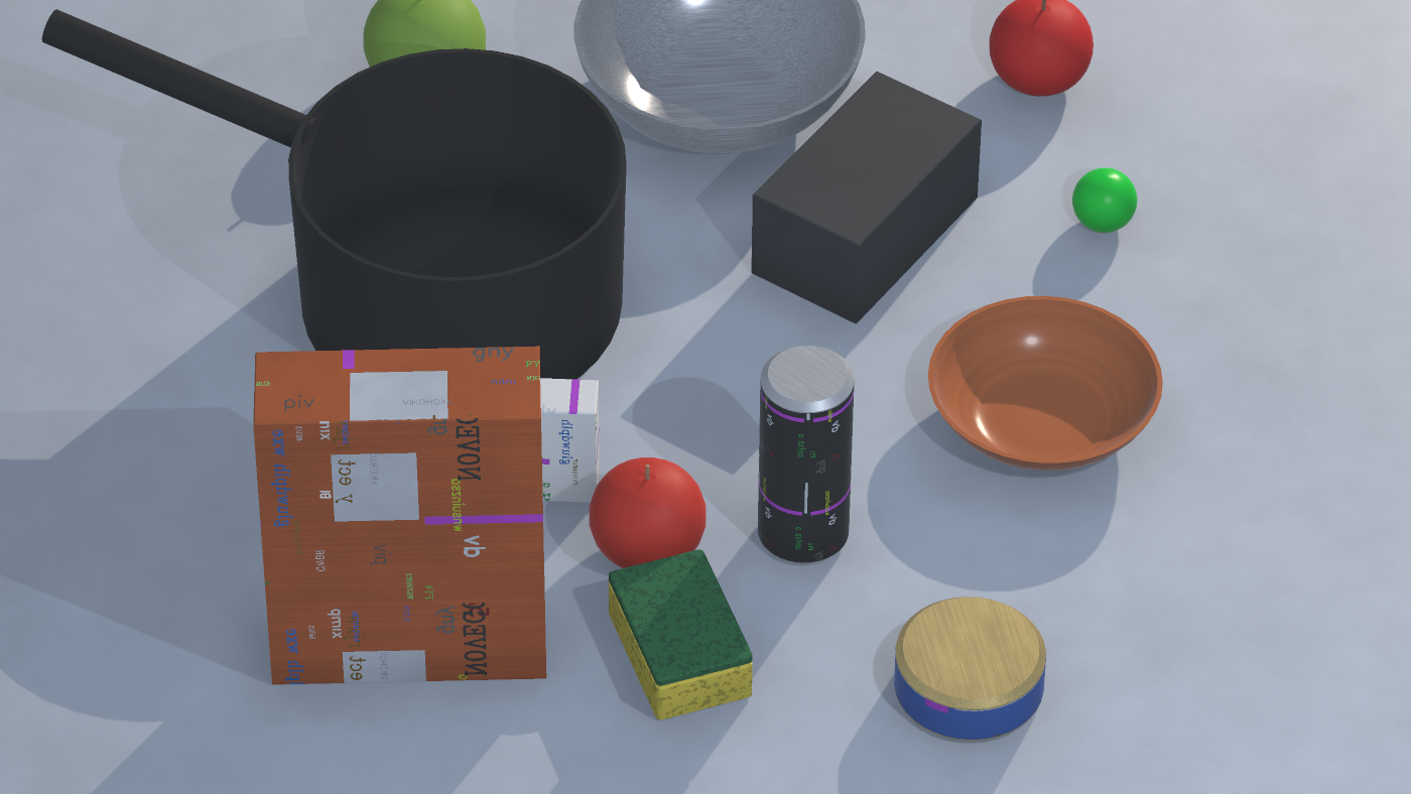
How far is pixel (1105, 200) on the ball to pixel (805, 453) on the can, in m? 0.34
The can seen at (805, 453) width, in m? 0.05
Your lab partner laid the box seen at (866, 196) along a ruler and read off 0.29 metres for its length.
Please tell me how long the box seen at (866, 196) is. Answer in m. 0.29
